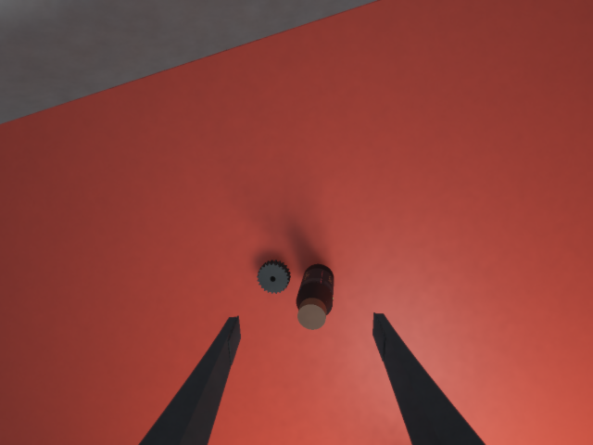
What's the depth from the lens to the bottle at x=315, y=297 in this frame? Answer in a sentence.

The distance between the lens and the bottle at x=315, y=297 is 291mm.

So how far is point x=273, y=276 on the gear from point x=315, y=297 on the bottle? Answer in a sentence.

The 3D distance between point x=273, y=276 on the gear and point x=315, y=297 on the bottle comes to 102mm.

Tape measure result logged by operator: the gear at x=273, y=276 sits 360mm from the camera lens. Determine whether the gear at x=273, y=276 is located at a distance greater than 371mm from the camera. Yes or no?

No.

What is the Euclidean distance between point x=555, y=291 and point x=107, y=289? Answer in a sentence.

Going straight from point x=555, y=291 to point x=107, y=289 covers 592mm.

